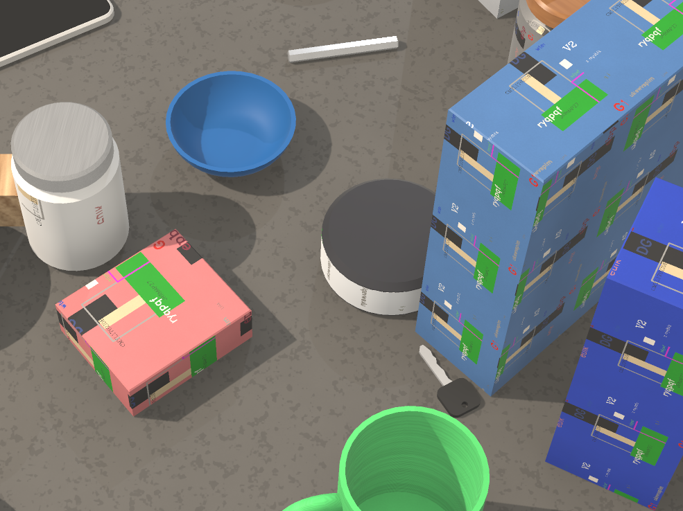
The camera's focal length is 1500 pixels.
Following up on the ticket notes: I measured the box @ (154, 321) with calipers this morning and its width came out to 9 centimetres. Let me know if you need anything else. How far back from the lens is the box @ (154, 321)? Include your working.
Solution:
Actual size ≈ 9.0 cm (your figure)
Endpoints: (89, 363), (219, 276)
Apparent size = √((219 − 89)² + (363 − 276)²) = 156 px
Distance from the camera = focal length × actual size ÷ apparent size = 1500 × 9.0 ÷ 156 = 86.5 cm
